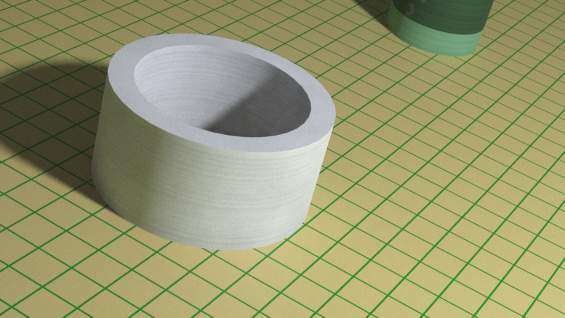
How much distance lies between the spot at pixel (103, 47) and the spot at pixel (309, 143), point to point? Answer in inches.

6.9

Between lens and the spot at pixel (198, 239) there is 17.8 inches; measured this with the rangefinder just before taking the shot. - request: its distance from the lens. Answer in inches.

17.8

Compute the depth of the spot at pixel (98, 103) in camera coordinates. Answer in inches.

21

